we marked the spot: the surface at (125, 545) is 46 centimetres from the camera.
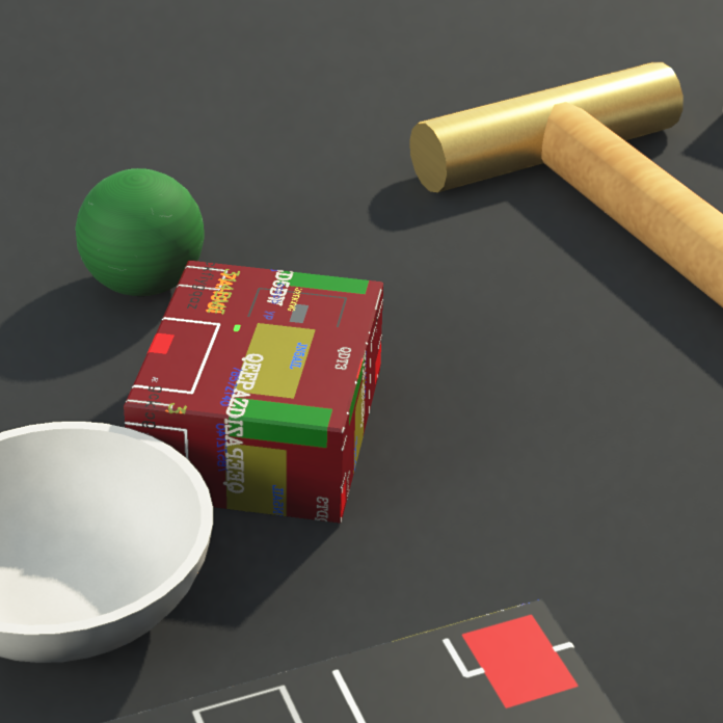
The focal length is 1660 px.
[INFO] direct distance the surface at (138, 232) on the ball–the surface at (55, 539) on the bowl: 11.7 centimetres
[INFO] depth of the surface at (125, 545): 46 centimetres
